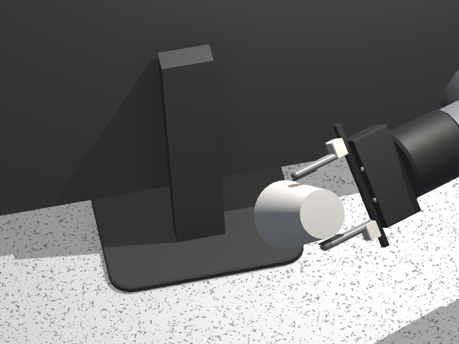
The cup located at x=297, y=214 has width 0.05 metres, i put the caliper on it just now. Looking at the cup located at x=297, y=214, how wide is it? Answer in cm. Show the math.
Actual span ≈ 5.0 cm (given)
There's nothing to calculate: the width is 5.0 cm.
